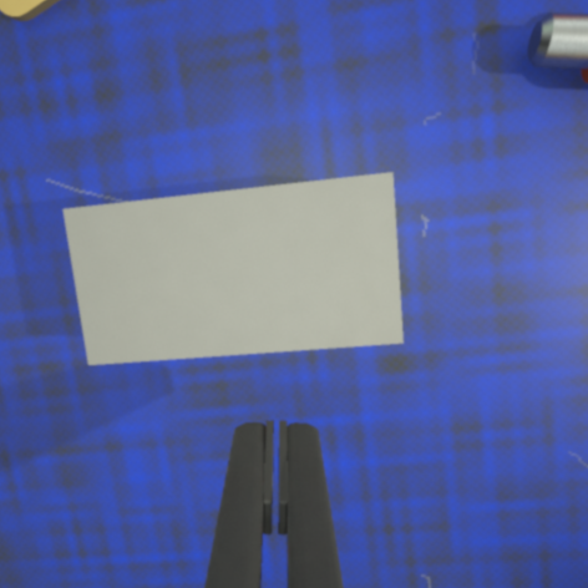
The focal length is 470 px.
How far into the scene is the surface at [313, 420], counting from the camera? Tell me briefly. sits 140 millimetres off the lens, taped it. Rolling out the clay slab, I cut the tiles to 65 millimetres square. That's 140 millimetres.
